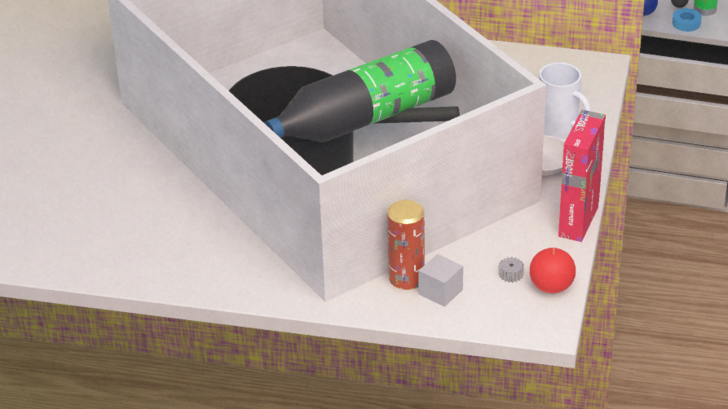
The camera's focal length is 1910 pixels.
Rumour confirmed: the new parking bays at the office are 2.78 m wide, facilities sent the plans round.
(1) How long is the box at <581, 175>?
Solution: 0.2 m.
